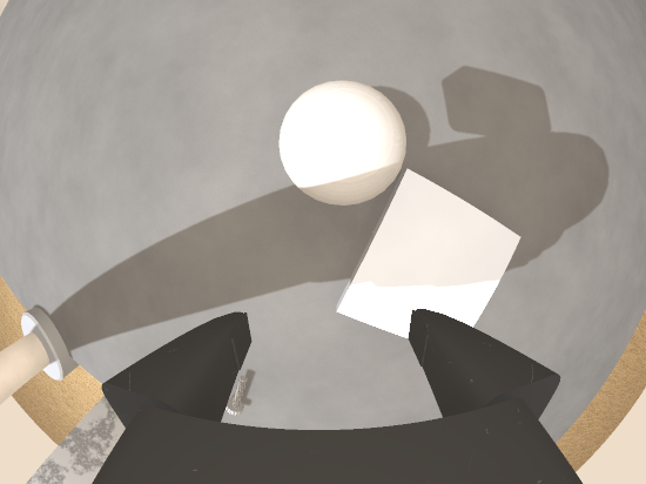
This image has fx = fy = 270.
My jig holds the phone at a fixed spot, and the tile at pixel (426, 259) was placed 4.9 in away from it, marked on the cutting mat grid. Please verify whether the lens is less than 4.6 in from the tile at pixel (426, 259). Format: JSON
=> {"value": false}
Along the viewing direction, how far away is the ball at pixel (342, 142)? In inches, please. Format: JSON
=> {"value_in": 3}
